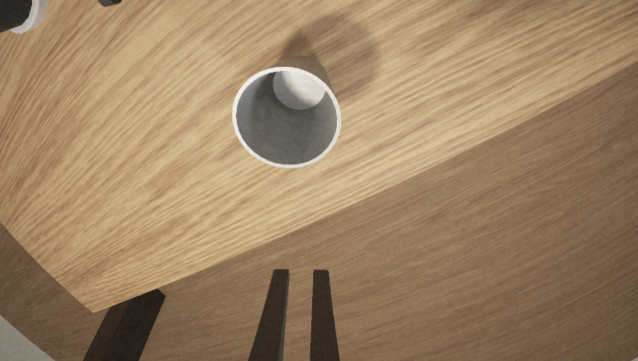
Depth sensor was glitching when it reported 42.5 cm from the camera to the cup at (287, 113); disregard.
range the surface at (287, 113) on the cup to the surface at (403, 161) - 14 cm.
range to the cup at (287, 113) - 34.6 cm.
